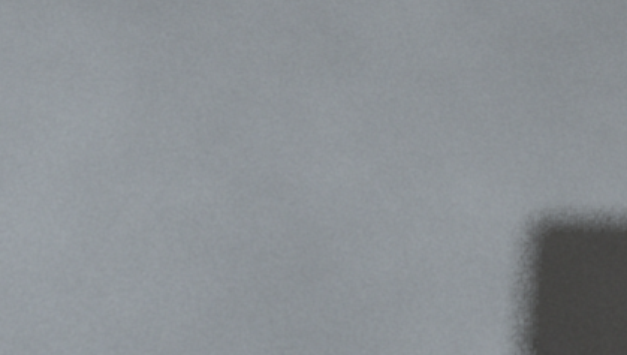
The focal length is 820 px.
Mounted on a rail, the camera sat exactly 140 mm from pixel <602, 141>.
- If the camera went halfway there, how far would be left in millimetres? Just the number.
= 70
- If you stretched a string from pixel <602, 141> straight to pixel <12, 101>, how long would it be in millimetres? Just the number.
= 96
